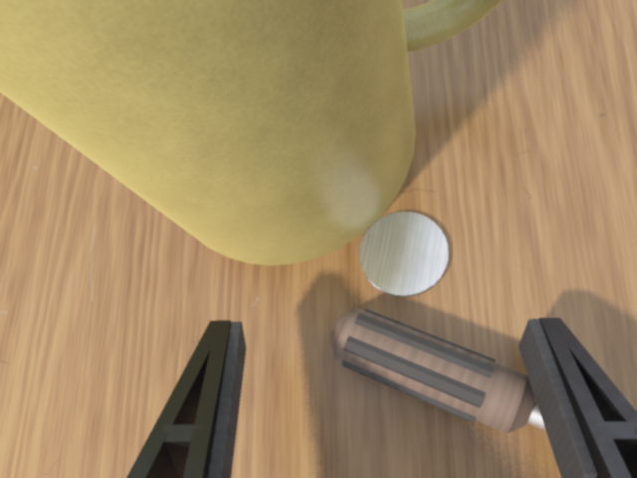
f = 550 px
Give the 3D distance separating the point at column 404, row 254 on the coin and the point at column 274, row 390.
Approx. 0.049 meters.

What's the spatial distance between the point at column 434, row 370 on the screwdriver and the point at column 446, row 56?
Approx. 0.093 meters.

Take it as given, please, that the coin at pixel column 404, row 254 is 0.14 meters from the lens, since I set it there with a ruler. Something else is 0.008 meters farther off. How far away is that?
0.148 meters.

